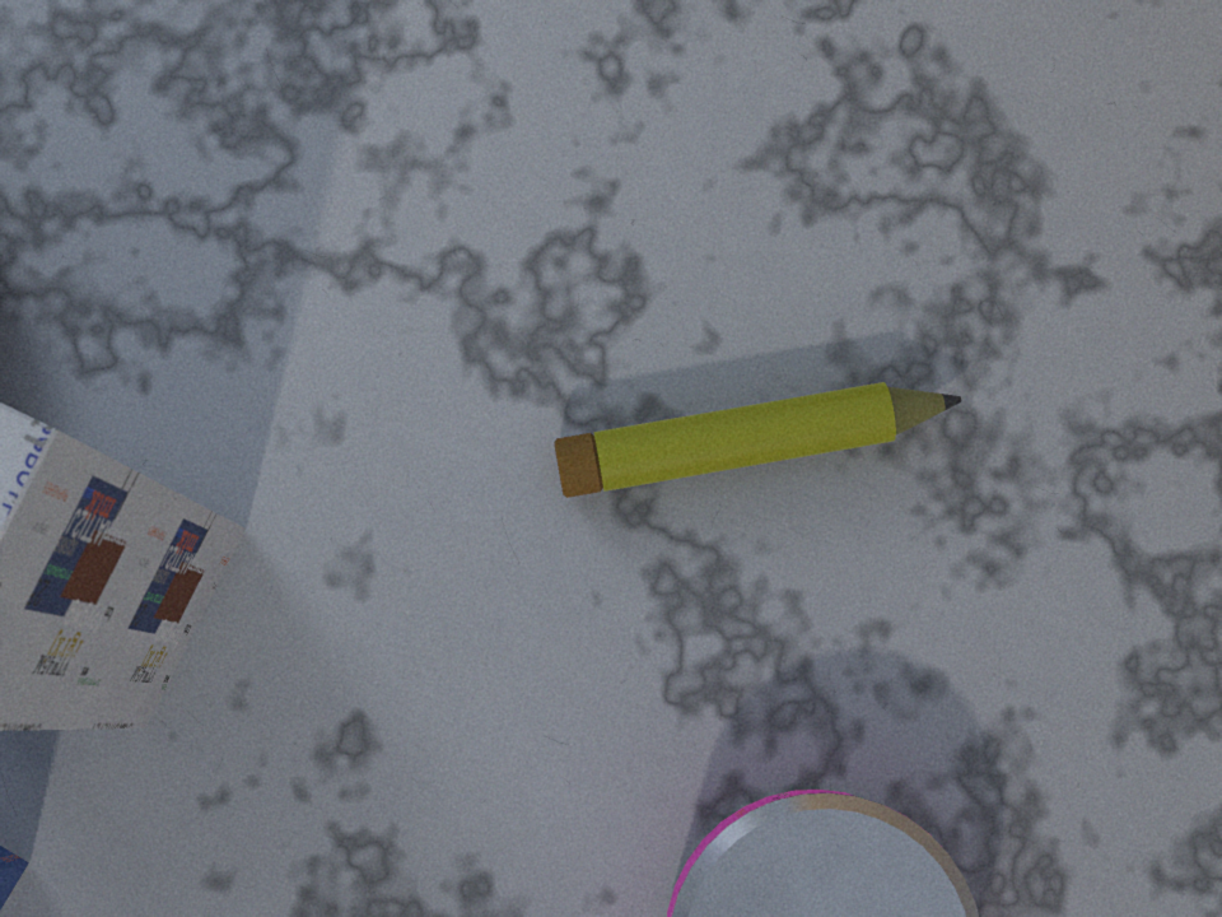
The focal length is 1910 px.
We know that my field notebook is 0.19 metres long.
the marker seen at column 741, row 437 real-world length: 0.12 metres
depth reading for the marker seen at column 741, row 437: 0.54 metres
